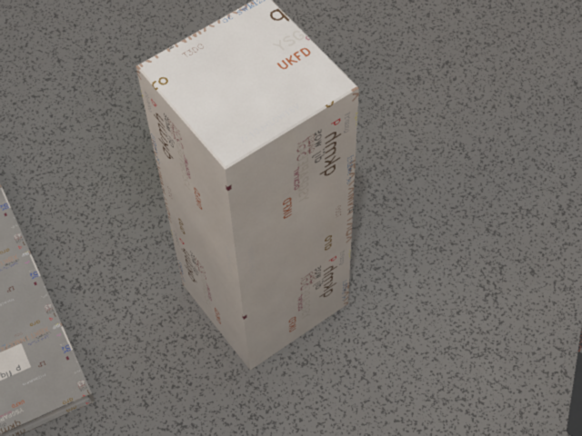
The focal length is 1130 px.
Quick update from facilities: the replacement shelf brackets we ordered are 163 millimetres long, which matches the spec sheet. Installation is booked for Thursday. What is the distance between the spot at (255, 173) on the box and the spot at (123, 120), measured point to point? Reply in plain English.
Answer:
Somewhere around 259 millimetres.
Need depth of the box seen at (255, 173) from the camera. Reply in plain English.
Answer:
I'd estimate 464 millimetres.
